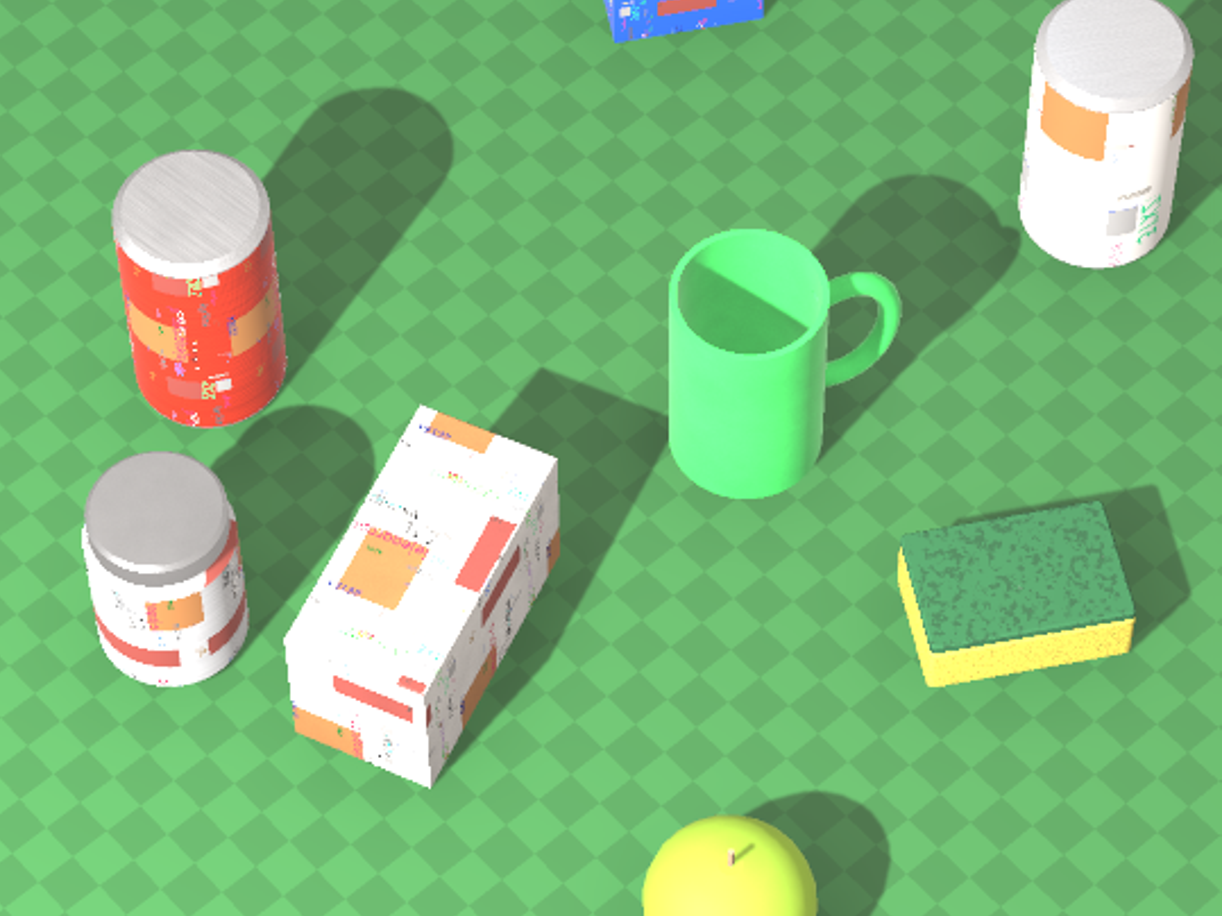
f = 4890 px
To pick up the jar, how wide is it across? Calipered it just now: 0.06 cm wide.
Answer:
That 0.06 cm doesn't fit this picture. I'd estimate 0.06 m.
